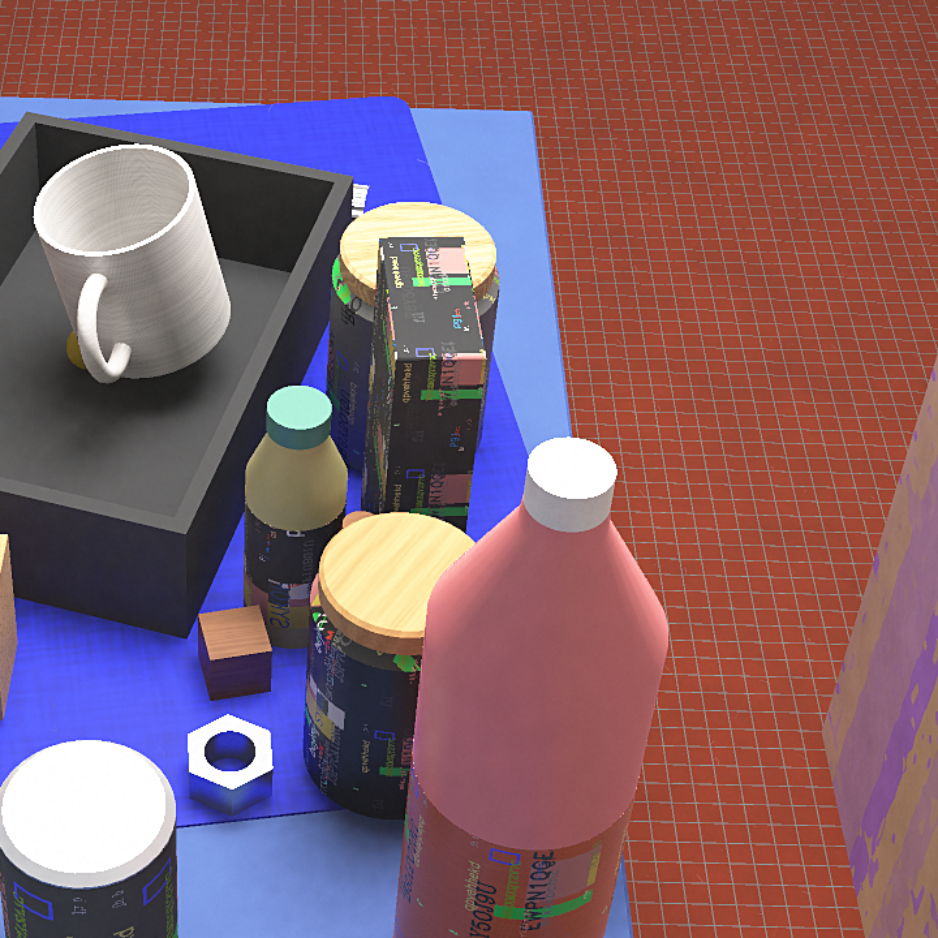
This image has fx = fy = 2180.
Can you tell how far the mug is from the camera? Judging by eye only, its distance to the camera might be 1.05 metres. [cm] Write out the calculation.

Real size: about 12.5 cm
Edges: (97, 151), (171, 371)
Size in pixels = sqrt((171 - 97)^2 + (371 - 151)^2) = 232 px
Depth = focal length * real size / size in pixels = 2180 * 12.5 / 232 = 117.5 cm
